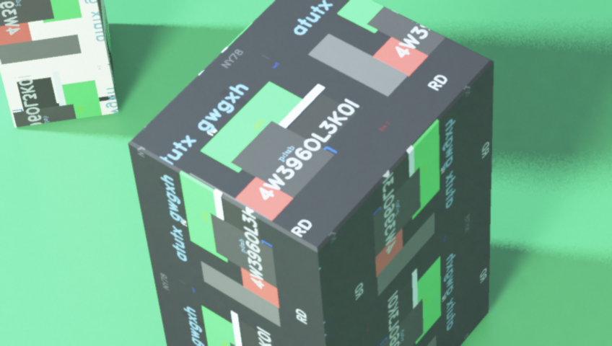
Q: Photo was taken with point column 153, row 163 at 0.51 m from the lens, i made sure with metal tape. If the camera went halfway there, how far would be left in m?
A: 0.255 m
